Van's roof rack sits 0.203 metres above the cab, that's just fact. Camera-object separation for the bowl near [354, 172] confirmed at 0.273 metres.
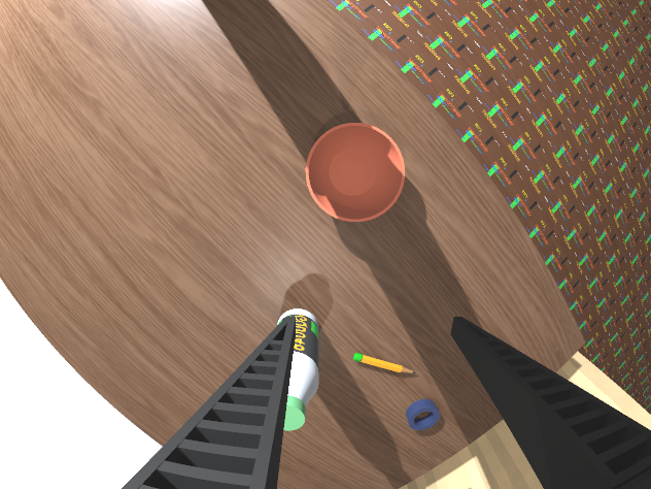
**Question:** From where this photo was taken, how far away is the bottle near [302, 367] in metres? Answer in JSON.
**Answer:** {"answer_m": 0.217}

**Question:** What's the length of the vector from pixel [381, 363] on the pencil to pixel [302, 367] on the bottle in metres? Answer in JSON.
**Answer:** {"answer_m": 0.125}

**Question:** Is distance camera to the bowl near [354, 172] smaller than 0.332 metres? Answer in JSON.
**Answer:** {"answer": true}

